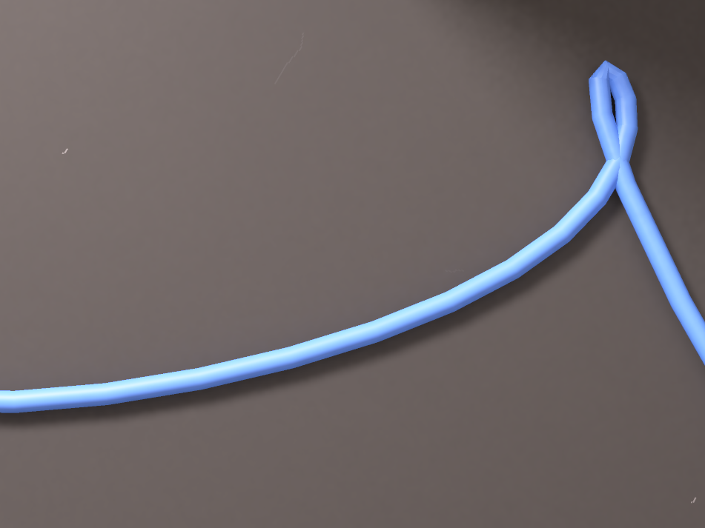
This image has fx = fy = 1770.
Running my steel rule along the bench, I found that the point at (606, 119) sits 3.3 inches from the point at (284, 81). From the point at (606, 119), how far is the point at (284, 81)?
3.3 inches
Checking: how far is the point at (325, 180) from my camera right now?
approximately 17.9 inches
